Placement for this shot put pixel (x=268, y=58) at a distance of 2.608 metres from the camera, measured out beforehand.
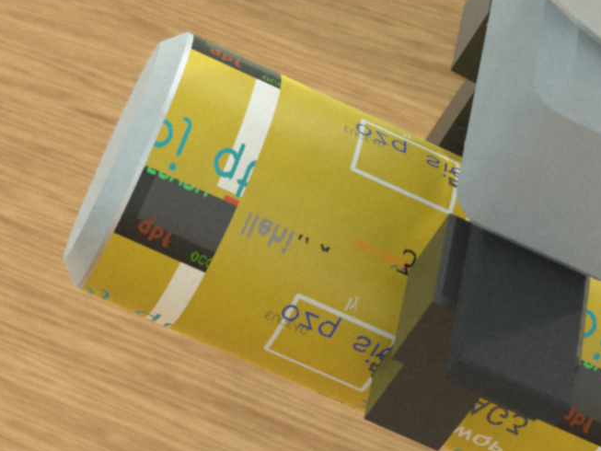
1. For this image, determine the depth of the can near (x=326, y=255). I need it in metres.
0.383
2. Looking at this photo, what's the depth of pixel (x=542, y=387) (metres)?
0.33
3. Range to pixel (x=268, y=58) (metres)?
2.608
